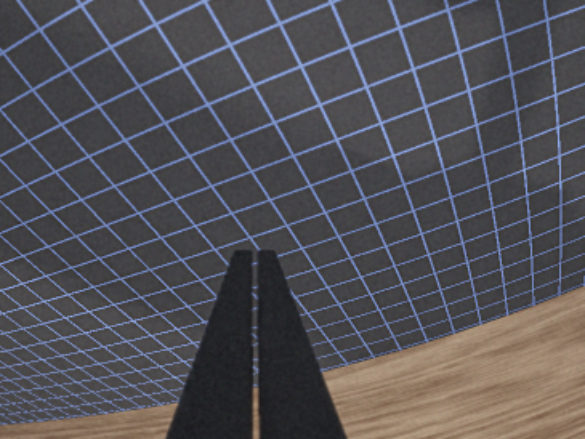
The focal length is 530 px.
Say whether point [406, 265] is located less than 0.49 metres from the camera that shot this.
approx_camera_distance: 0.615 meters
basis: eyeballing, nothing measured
Yes
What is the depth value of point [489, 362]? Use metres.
0.481 metres
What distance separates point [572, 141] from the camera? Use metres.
0.157 metres
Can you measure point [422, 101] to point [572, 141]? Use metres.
0.06 metres
